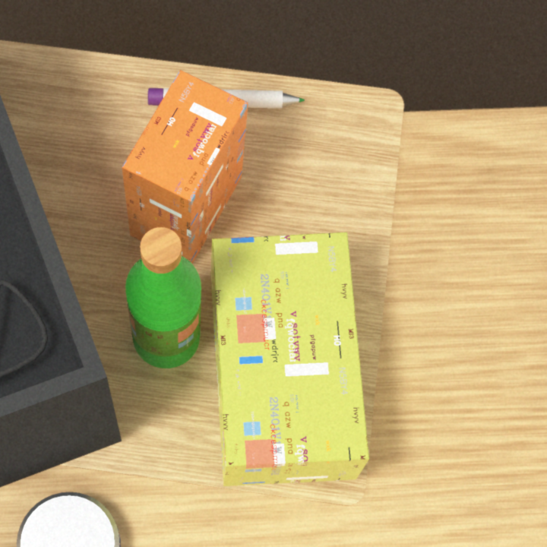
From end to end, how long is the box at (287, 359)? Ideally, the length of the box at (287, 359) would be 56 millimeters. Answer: 206 millimeters
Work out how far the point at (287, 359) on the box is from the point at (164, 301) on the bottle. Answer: 125 millimeters
